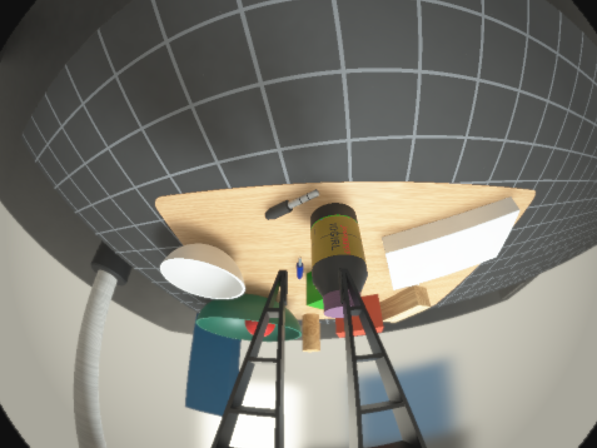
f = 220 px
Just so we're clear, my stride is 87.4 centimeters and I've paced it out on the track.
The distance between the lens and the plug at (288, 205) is 18.9 centimeters.
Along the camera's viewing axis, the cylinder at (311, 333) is 41.7 centimeters out.
